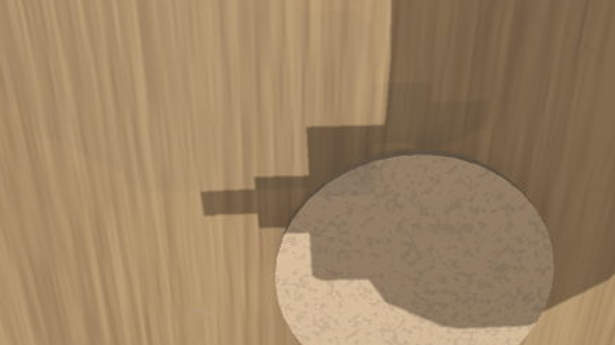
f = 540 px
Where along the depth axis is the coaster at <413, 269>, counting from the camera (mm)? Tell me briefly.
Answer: The camera sees the coaster at <413, 269> at a depth of 172 millimeters.
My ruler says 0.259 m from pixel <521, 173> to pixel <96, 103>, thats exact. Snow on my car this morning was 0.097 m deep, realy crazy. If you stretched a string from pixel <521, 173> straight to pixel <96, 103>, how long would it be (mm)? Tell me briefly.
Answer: The distance from pixel <521, 173> to pixel <96, 103> is 259 millimeters.
